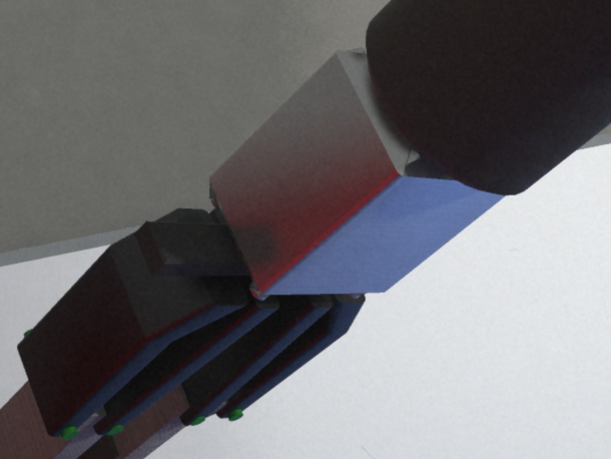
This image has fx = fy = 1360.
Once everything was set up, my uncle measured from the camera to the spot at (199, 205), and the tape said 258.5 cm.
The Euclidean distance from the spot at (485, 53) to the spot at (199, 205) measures 232.8 cm.
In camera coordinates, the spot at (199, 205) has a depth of 258.5 cm.
